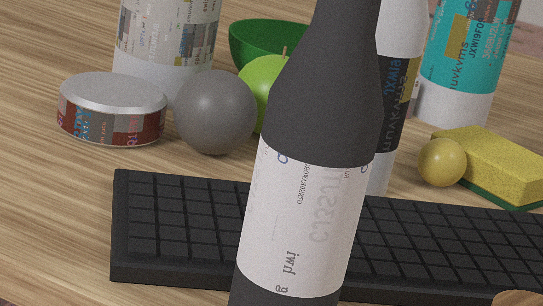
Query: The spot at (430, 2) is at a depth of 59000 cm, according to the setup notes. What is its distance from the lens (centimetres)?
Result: That 59000 cm doesn't fit this picture. I'd estimate 509.1 cm.
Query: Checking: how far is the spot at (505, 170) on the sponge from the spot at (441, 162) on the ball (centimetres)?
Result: Somewhere around 5.1 cm.
